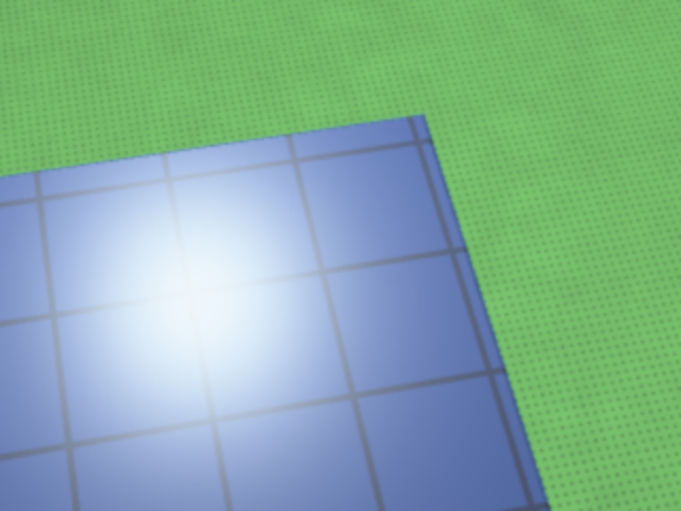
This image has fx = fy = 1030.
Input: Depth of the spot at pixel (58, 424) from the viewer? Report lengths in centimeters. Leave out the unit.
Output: 32.6
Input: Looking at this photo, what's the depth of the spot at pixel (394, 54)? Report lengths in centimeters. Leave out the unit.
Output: 150.5
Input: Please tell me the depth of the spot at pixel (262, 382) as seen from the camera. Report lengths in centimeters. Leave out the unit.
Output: 34
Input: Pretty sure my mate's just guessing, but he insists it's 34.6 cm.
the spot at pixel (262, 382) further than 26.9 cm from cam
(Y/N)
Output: Y
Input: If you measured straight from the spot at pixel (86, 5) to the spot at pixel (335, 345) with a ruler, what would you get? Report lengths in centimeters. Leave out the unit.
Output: 127
